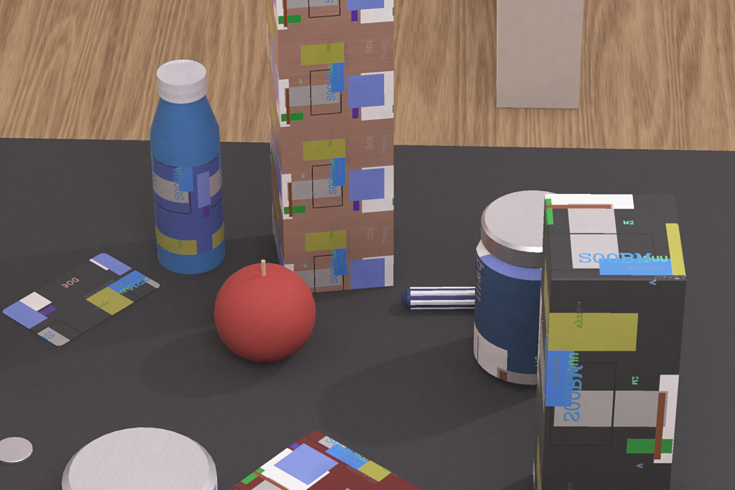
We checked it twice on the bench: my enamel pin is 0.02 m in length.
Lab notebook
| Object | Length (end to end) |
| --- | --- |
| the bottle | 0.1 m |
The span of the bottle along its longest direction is 0.1 m.
